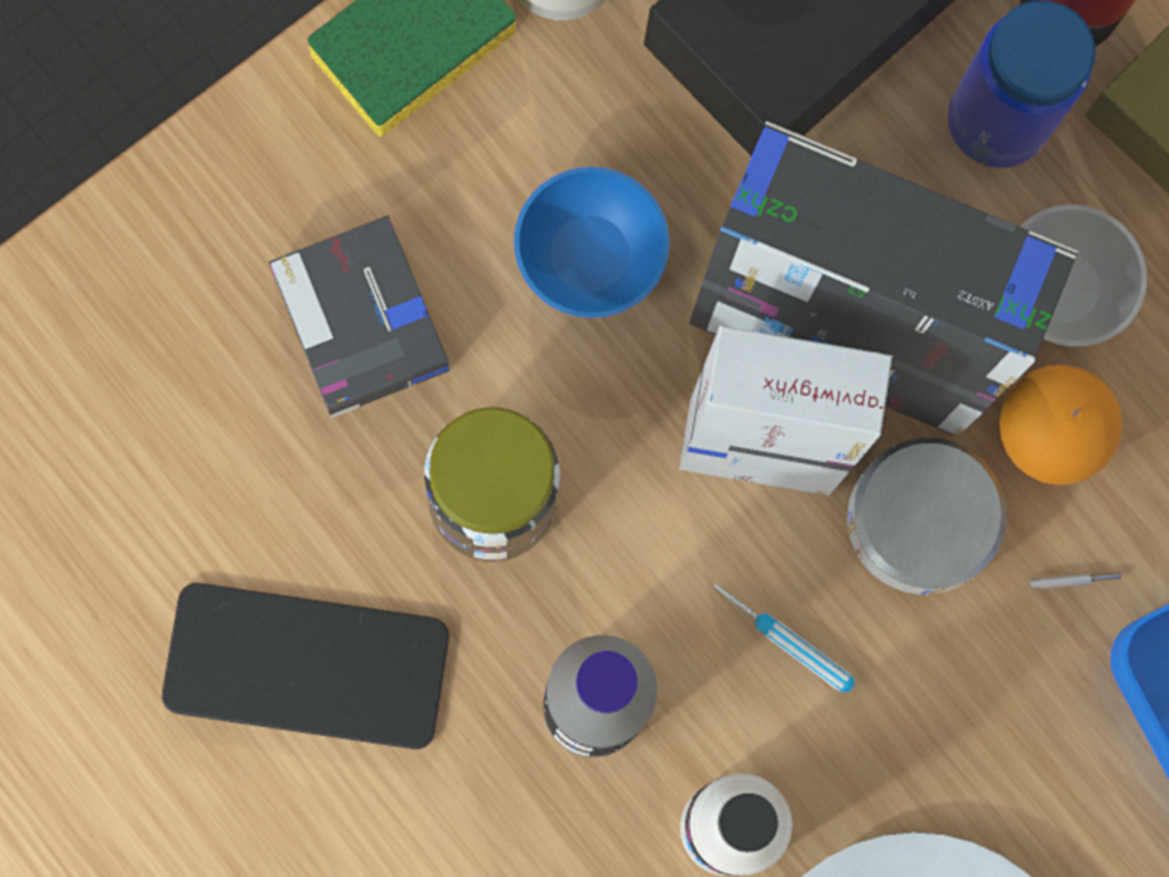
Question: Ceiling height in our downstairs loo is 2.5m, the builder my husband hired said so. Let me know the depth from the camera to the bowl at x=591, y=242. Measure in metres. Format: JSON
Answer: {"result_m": 1.44}

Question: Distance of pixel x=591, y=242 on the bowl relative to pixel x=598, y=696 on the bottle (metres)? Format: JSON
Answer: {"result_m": 0.32}

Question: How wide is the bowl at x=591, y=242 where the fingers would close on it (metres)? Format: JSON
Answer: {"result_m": 0.09}

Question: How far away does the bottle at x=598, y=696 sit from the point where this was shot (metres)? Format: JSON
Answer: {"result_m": 1.22}

